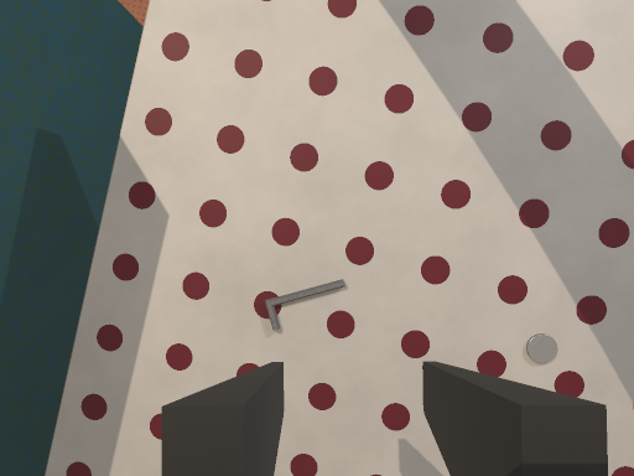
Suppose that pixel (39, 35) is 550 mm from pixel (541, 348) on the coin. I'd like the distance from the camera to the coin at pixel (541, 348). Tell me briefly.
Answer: That's 219 mm.
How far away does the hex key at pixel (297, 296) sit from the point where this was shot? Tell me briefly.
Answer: 224 mm from the camera.
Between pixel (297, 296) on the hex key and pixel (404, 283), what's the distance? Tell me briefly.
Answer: I get 69 mm.
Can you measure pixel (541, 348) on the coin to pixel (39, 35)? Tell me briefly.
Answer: I get 550 mm.
